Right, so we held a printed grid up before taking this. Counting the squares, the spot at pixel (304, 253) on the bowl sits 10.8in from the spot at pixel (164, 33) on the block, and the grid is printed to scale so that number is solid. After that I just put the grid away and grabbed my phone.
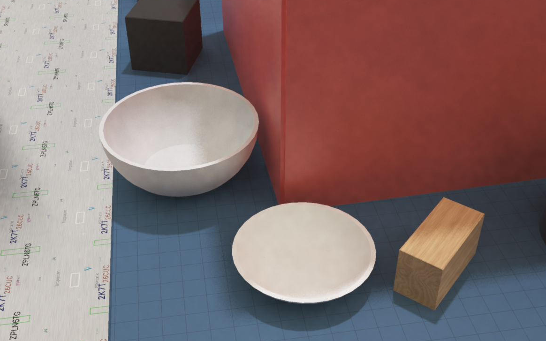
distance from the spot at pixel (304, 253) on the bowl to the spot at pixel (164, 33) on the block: 10.8in.
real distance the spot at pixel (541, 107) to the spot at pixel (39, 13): 89.5in.
